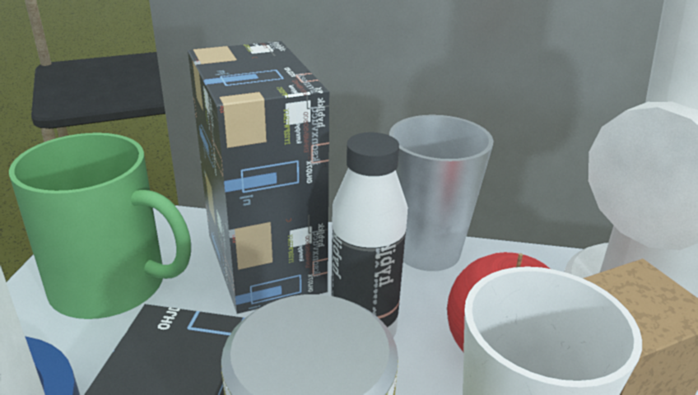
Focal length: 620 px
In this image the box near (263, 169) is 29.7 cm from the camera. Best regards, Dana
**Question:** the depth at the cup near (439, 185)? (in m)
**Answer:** 0.333

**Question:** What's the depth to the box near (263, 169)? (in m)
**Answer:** 0.297

